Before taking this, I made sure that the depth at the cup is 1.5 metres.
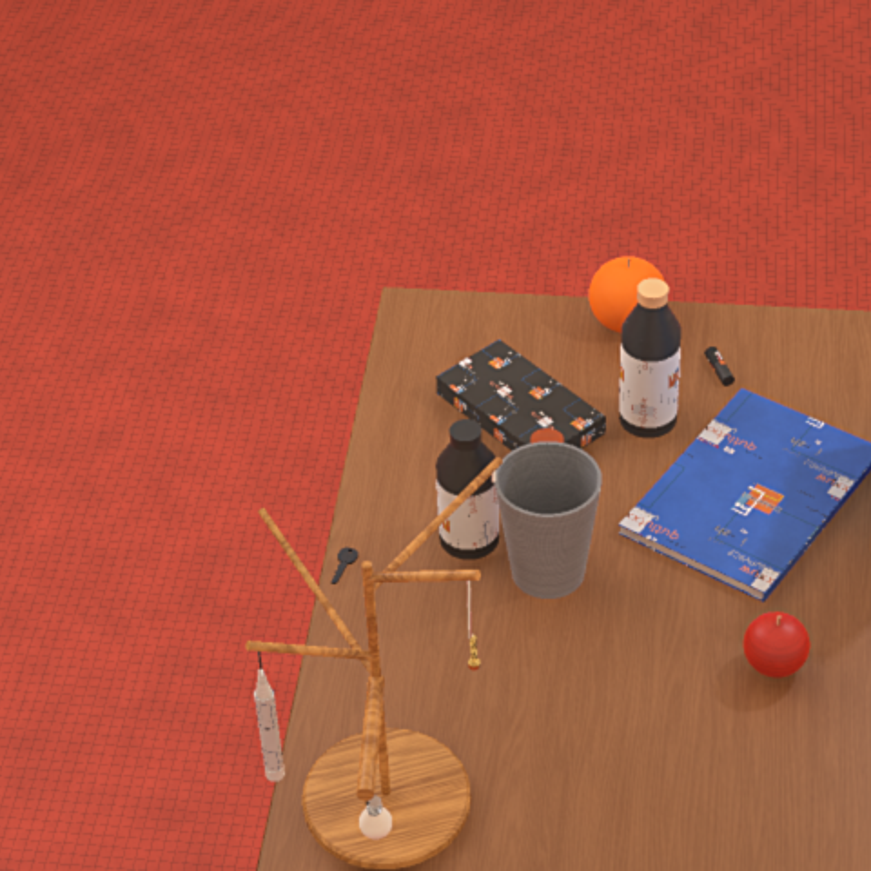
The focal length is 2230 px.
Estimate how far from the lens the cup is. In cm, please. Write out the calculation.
Depth: about 150.0 cm (as stated)
There's nothing to calculate: the depth is 150.0 cm.
